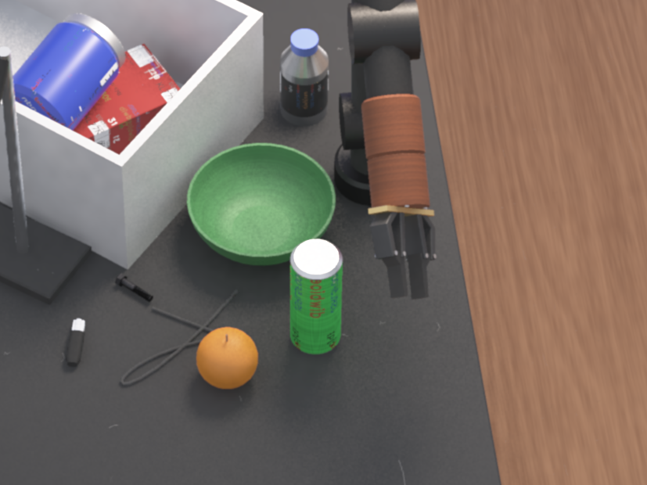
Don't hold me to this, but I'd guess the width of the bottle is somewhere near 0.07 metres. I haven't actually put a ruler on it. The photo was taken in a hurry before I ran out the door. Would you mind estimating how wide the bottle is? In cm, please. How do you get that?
Distance from the camera ≈ 347.7 cm
Edge pixels: (280, 77), (328, 77)
Apparent size = 328 - 280 = 48 px
Focal length ≈ 3160 px
Physical size = distance from the camera × apparent size / focal length = 347.7 × 48 / 3160 = 5.3 cm
